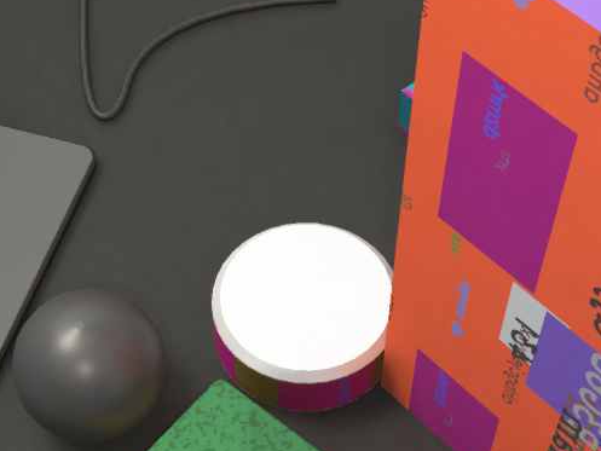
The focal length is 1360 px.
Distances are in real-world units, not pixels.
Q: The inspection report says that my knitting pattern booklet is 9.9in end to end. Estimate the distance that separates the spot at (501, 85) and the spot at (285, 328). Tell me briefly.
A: Straight line: 8.4in.
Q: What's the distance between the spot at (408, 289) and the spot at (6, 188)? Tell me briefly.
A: It comes to 9.3in.
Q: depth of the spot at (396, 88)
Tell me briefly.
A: Estimated at 28.5in.
